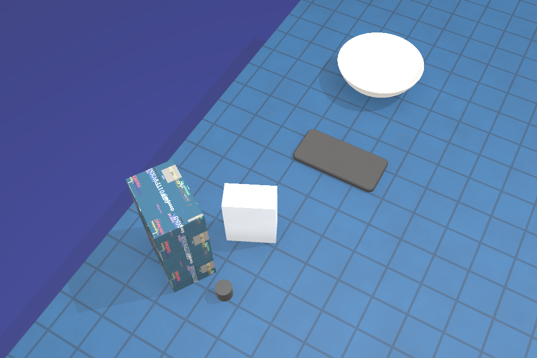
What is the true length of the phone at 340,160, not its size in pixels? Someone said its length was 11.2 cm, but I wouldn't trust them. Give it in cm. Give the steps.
Distance ≈ 90.8 cm
Opposite edges: (300, 142), (380, 177)
Size in pixels = √((380 - 300)² + (177 - 142)²) = 87 px
Focal length ≈ 570 px
Real size = distance × size in pixels / focal length = 90.8 × 87 / 570 = 13.9 cm
